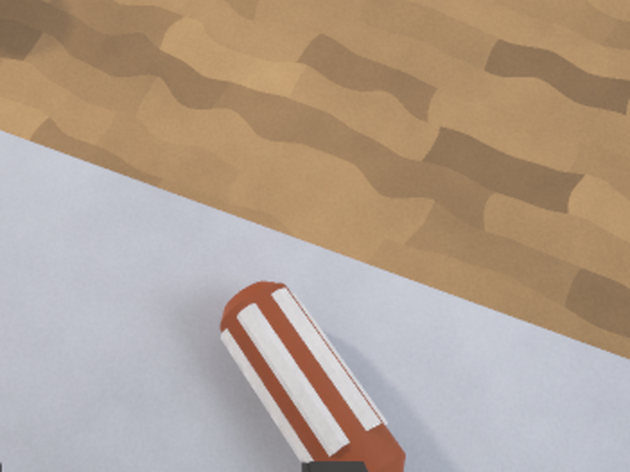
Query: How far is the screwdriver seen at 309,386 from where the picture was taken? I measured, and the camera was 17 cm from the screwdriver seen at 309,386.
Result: 17 cm
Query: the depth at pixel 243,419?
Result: 18.5 cm
